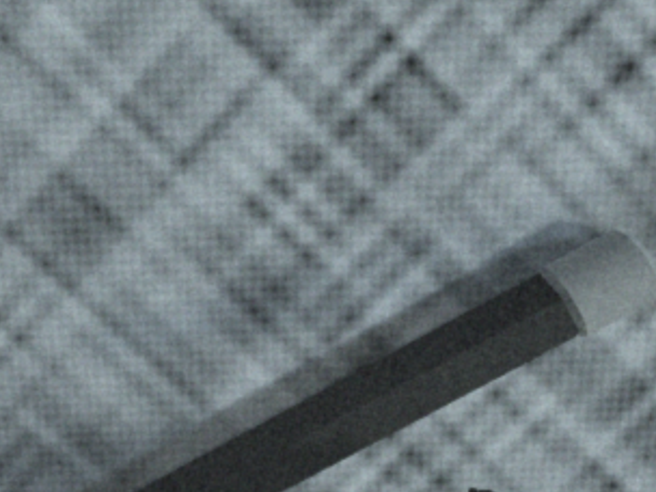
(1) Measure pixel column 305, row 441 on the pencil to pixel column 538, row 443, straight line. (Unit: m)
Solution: 0.037m
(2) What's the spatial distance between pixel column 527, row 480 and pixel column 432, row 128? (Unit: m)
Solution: 0.055m
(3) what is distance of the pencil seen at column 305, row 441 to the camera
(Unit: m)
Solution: 0.112m
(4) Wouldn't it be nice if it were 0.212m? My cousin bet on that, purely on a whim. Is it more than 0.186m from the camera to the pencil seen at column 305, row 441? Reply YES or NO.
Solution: NO
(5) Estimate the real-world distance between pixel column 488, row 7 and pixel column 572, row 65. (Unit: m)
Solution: 0.014m
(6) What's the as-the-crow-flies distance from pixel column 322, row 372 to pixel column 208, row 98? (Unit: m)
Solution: 0.042m
